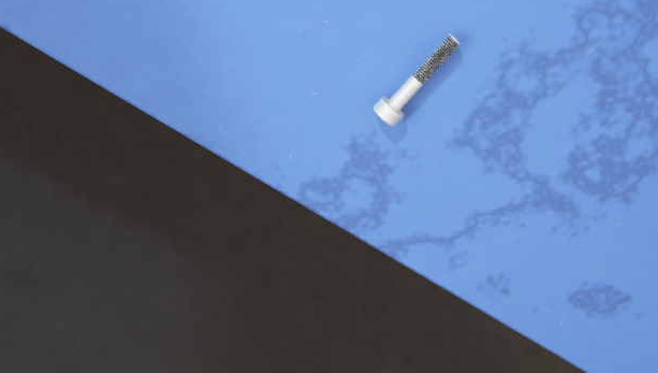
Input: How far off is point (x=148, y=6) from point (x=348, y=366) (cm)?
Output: 49.4 cm.
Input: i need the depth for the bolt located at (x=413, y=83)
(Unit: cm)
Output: 24.6 cm.
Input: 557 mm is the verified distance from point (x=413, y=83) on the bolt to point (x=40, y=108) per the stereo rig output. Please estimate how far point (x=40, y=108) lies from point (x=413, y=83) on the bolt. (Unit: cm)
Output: 55.7 cm.
